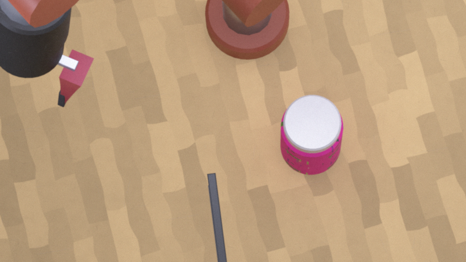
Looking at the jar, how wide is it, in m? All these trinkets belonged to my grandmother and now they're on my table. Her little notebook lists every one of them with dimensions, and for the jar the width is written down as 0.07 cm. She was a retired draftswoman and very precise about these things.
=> I think there's been a mix-up: it looks like 0.07 m, not 0.07 cm.
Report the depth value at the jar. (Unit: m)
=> roughly 2.24 m
